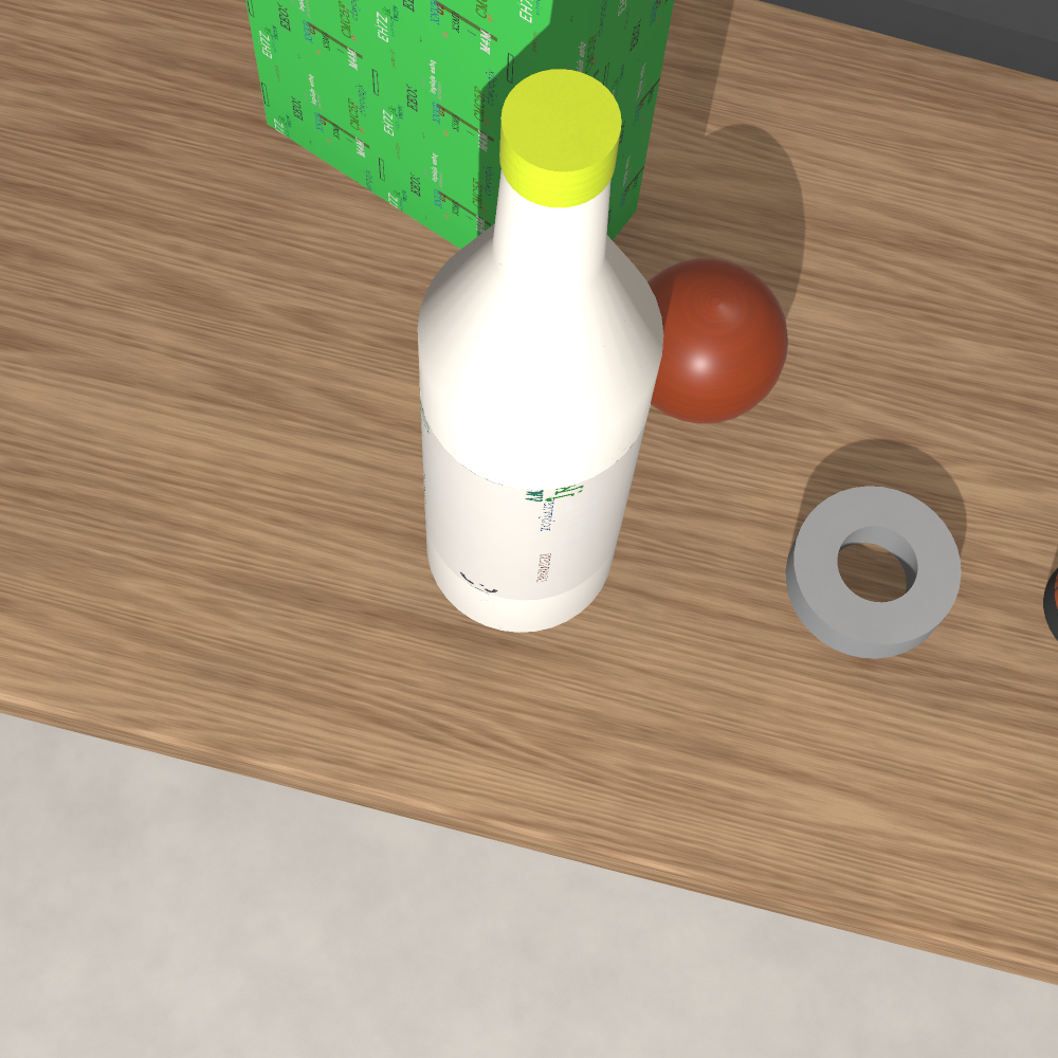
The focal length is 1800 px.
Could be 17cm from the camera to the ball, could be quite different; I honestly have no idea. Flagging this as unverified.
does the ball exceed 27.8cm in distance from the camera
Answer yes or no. yes
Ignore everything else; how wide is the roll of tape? 6.6cm
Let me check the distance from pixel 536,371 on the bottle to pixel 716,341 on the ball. 18.9cm
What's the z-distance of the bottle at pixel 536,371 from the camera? 52.1cm
